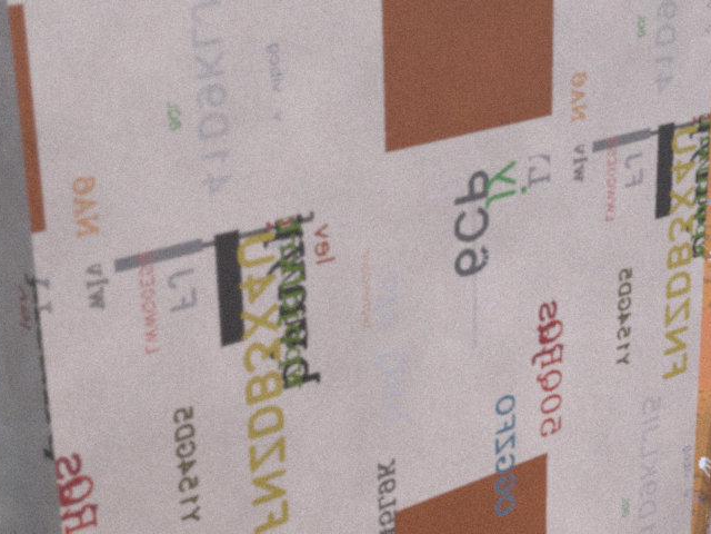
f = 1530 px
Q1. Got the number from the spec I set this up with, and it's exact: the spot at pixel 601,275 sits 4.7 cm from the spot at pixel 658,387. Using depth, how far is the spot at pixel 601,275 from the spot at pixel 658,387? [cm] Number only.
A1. 4.7

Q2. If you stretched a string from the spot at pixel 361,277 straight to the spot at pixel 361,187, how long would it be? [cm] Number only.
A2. 2.2

